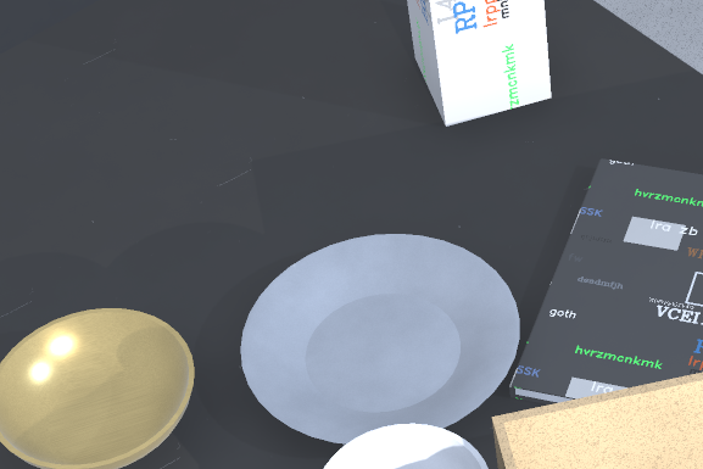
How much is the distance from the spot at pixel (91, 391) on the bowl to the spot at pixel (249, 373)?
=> approximately 95 millimeters
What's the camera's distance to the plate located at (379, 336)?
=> approximately 1138 millimeters
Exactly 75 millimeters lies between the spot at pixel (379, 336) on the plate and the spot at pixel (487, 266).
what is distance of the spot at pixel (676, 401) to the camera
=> approximately 946 millimeters
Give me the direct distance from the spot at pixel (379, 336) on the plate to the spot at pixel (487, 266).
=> 75 millimeters
